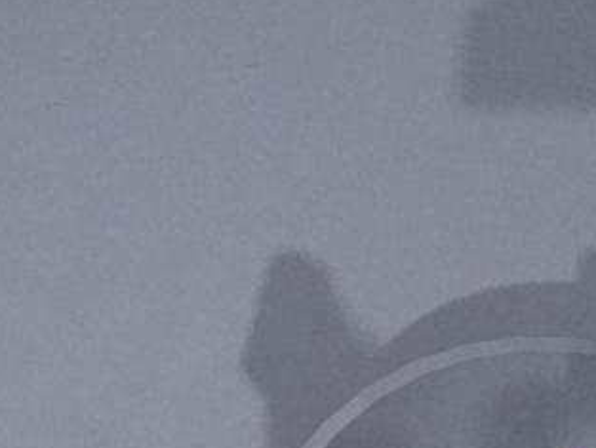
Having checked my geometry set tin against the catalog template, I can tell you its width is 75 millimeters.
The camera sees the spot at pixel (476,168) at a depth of 219 millimeters.
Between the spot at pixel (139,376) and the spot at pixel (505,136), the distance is 128 millimeters.
